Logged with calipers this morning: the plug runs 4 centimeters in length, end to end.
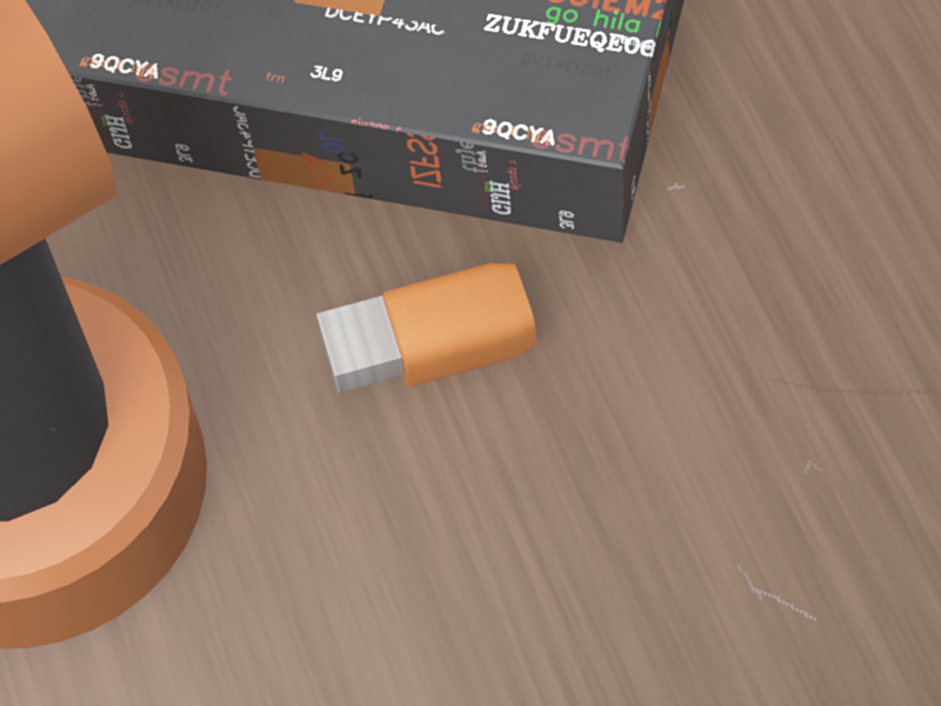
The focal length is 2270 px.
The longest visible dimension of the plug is 4 centimeters.
